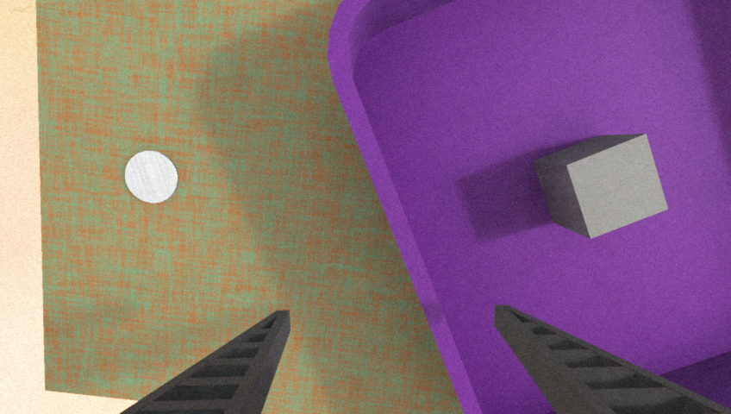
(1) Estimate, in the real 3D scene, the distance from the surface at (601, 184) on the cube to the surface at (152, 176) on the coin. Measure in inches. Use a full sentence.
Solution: The surface at (601, 184) on the cube and the surface at (152, 176) on the coin are 8 in apart.
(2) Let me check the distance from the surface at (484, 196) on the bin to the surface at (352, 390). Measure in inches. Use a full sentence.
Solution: The distance from the surface at (484, 196) on the bin to the surface at (352, 390) is 4.9 in.
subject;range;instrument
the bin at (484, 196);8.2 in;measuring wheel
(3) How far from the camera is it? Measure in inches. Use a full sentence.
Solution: The depth of the bin at (484, 196) is 8.2 in.
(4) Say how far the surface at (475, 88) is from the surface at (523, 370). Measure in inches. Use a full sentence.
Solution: The surface at (475, 88) and the surface at (523, 370) are 6.4 in apart.
